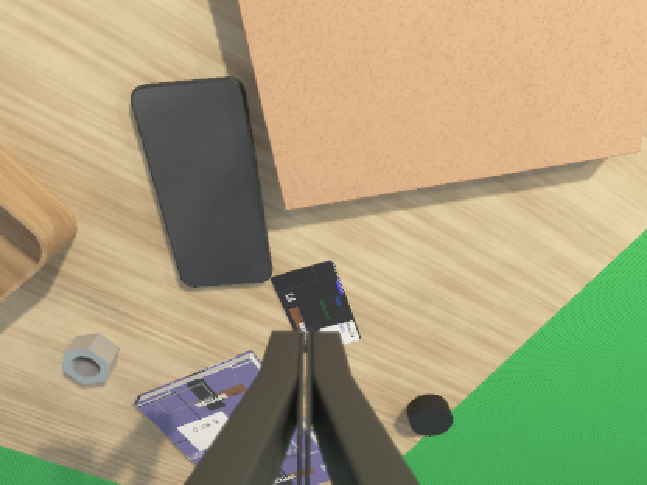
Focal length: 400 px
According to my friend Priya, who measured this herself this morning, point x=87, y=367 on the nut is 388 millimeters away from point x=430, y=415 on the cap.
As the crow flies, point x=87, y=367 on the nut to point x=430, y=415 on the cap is 388 millimeters.
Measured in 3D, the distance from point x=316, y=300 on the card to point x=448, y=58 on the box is 246 millimeters.
